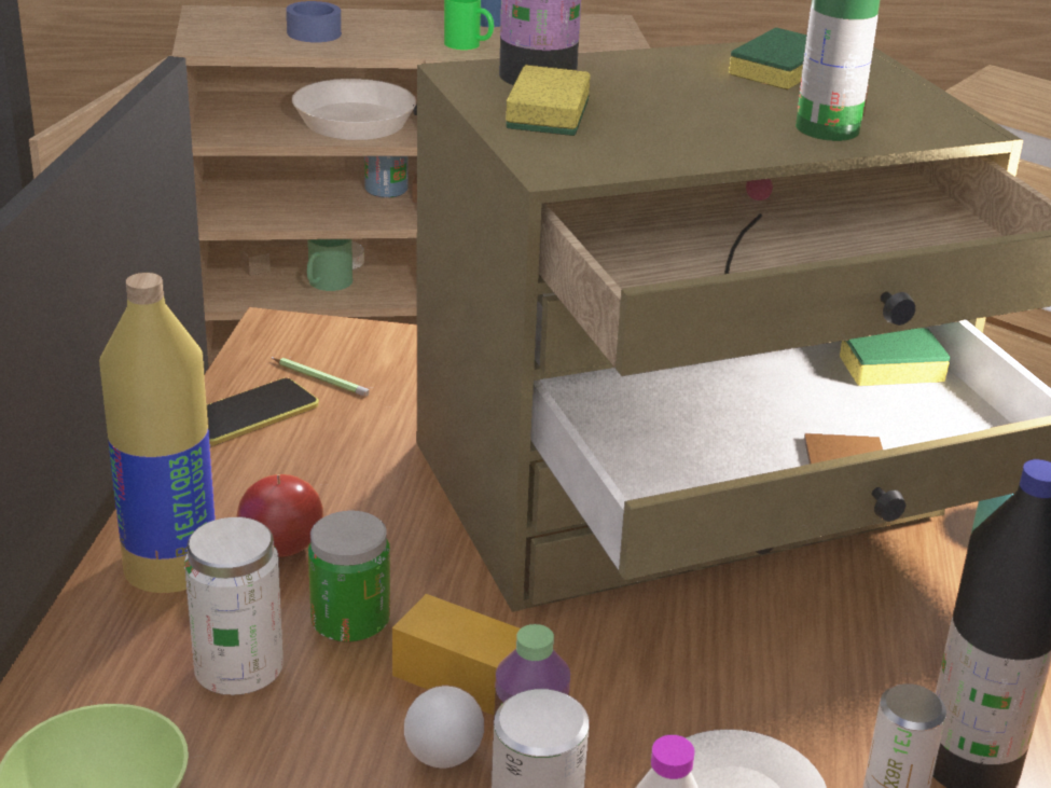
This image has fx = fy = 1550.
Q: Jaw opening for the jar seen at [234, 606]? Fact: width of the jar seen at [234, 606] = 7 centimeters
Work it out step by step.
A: Actual span = 7.0 cm, as given
No estimate is needed, so the answer is 7.0 cm.
